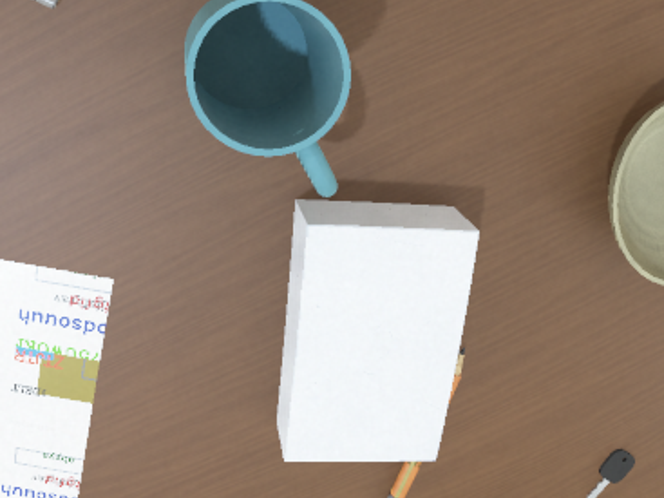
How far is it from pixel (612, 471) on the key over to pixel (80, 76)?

From pixel (612, 471) on the key to pixel (80, 76) it is 44.4 centimetres.

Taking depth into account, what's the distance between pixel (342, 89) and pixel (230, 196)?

In the real scene, pixel (342, 89) and pixel (230, 196) are separated by 13 centimetres, point to point.

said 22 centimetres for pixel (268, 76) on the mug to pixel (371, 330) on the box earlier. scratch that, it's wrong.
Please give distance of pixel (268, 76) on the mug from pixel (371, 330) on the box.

The distance from pixel (268, 76) on the mug to pixel (371, 330) on the box is 14.2 centimetres.

